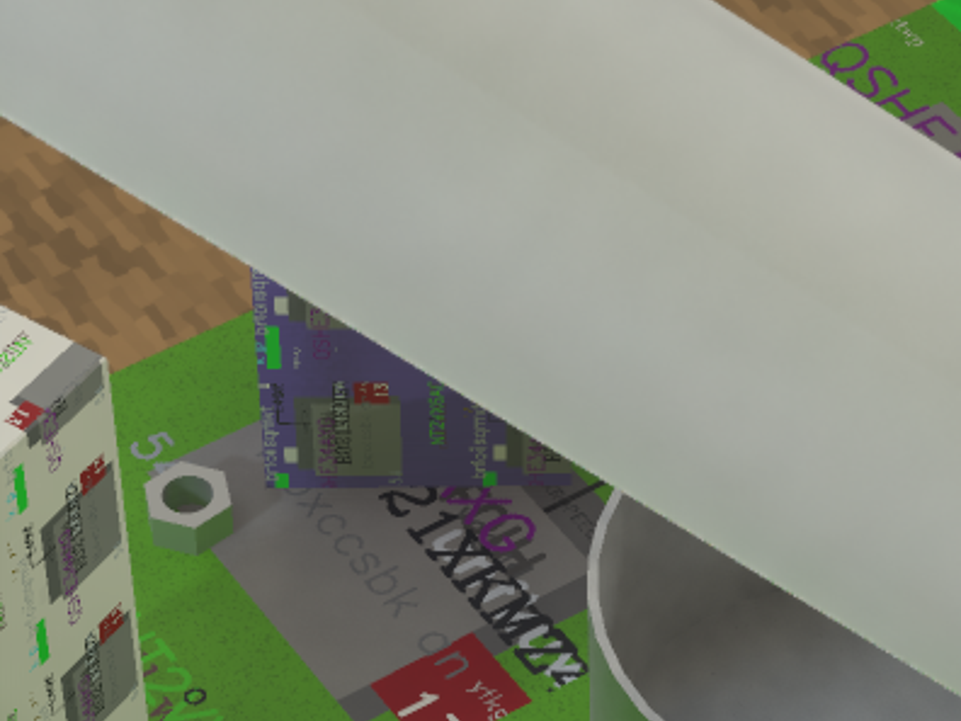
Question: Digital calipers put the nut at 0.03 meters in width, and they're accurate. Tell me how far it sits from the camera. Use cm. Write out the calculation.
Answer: Real size = 3.0 cm (given)
Opposite edges: (148, 515), (229, 501)
Apparent size = sqrt((229 - 148)**2 + (515 - 501)**2) = 82 px
Focal length ~ 3780 px
Distance = focal length * real size / apparent size = 3780 * 3.0 / 82 = 138.3 cm
